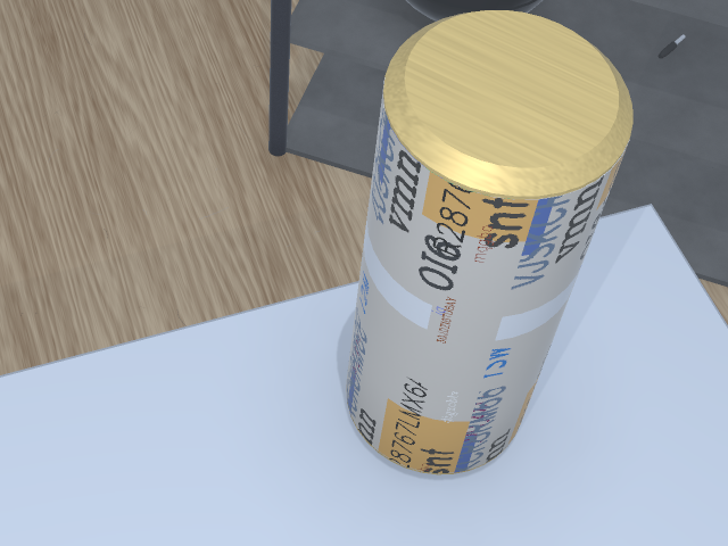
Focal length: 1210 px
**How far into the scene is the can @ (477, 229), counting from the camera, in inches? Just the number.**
10

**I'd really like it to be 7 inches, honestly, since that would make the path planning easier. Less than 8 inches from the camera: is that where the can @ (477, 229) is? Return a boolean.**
False

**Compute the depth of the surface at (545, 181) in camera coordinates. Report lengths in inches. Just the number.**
9

